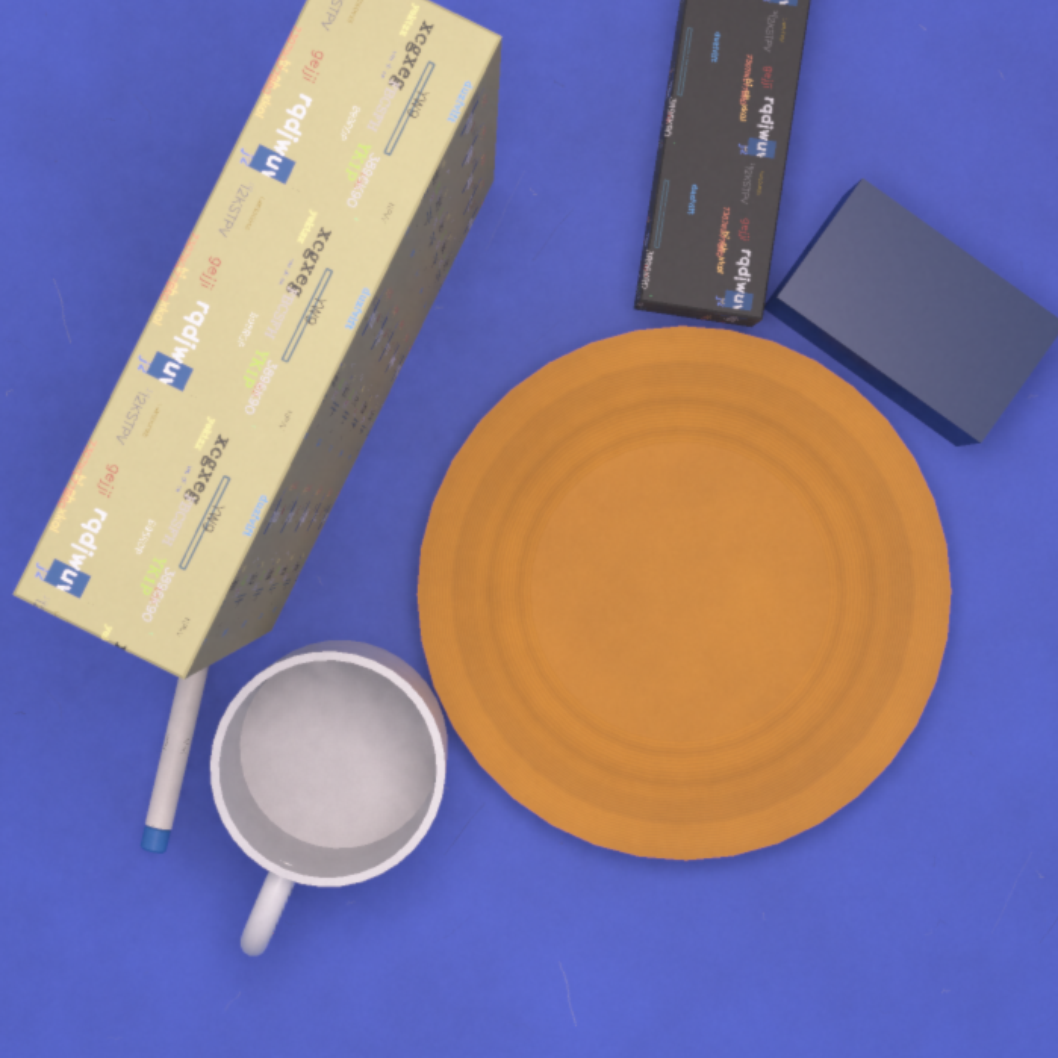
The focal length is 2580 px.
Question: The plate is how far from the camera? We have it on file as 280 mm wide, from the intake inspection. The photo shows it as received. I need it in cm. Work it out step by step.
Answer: Actual span = 28.0 cm (your figure)
Edge pixels: (496, 405), (871, 780)
Span in the image = sqrt((871 - 496)^2 + (780 - 405)^2) = 530 px
Distance from the camera = focal length * actual span / span in the image = 2580 * 28.0 / 530 = 136.3 cm
